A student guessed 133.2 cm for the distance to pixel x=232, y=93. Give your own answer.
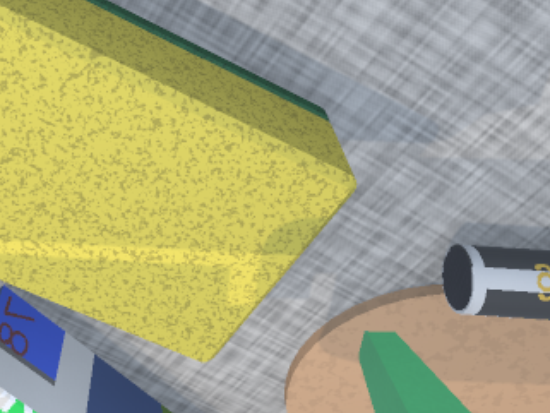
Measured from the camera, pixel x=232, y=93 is 13.7 cm away.
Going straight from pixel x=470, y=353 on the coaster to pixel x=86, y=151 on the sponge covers 14.2 cm.
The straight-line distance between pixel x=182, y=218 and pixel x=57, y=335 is 8.4 cm.
